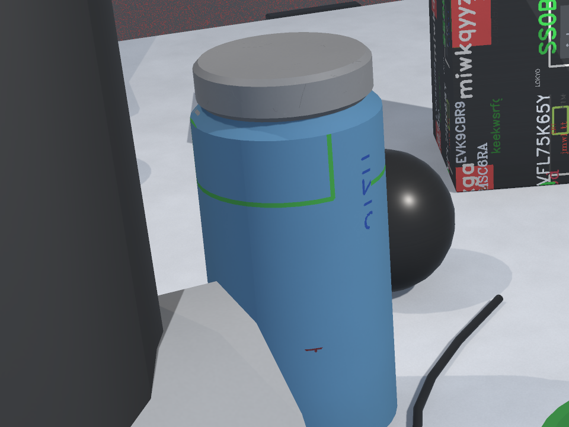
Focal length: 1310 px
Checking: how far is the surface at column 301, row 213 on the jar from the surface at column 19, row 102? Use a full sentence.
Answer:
A string stretched from the surface at column 301, row 213 on the jar to the surface at column 19, row 102 would measure 23.3 cm.
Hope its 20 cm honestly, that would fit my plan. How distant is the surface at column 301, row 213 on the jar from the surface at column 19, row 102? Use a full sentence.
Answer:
Measured in 3D, the distance from the surface at column 301, row 213 on the jar to the surface at column 19, row 102 is 23.3 cm.
